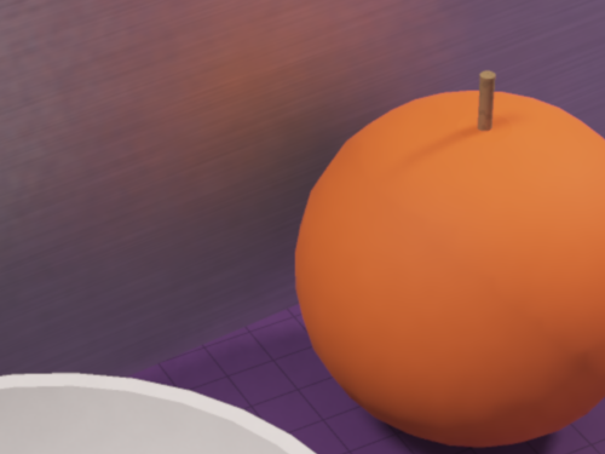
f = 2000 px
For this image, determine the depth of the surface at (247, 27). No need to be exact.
13in
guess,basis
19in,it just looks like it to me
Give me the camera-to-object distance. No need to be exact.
13in
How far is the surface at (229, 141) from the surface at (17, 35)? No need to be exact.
2in
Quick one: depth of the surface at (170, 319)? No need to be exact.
14in
